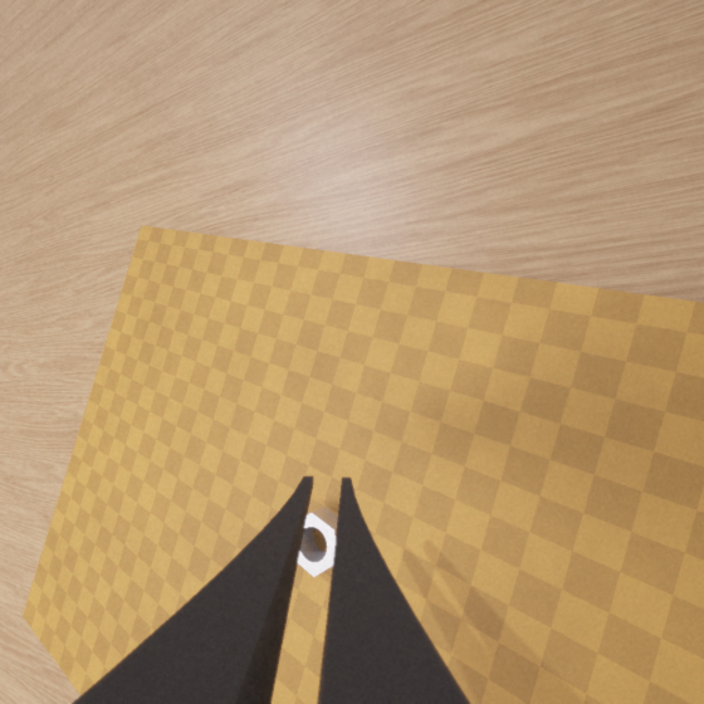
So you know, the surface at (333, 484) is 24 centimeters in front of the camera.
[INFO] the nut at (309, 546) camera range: 23 centimeters
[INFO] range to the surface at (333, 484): 24 centimeters
